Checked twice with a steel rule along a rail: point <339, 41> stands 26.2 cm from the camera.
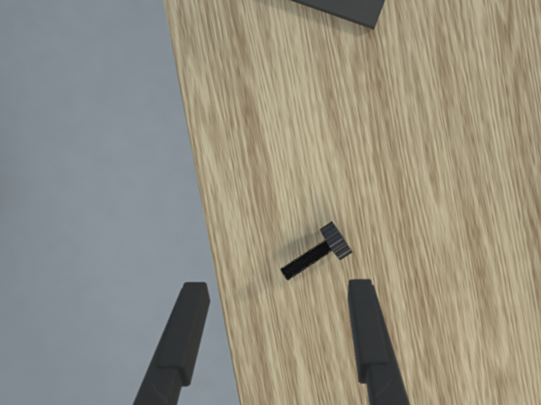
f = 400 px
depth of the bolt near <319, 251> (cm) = 25.3
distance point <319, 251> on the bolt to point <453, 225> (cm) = 9.1
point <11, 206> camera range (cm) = 126.6
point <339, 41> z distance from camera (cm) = 26.2
